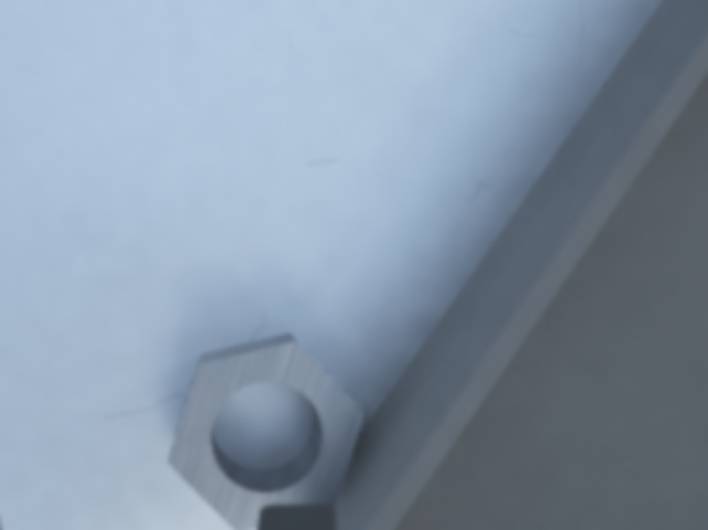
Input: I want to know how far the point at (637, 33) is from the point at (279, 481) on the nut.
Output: About 144 millimetres.
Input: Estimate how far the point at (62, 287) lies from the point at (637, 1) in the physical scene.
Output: About 161 millimetres.
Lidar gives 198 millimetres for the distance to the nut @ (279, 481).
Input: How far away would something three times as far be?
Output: 594 millimetres.
